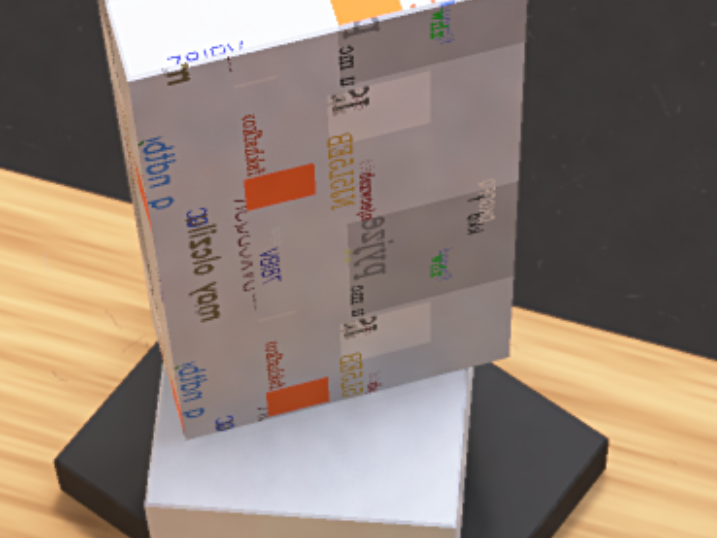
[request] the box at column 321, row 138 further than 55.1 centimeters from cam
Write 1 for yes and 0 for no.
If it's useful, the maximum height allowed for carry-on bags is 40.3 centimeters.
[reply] 1
